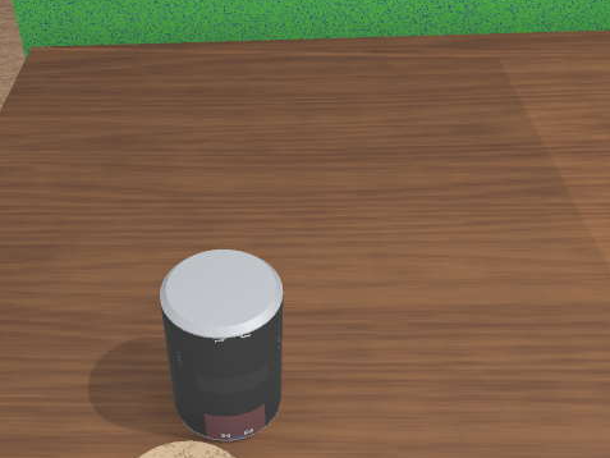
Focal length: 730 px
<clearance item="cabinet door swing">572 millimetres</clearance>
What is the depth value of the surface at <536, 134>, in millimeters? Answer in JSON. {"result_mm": 766}
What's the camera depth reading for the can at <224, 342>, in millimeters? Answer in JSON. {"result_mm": 406}
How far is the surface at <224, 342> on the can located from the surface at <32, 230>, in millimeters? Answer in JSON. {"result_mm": 306}
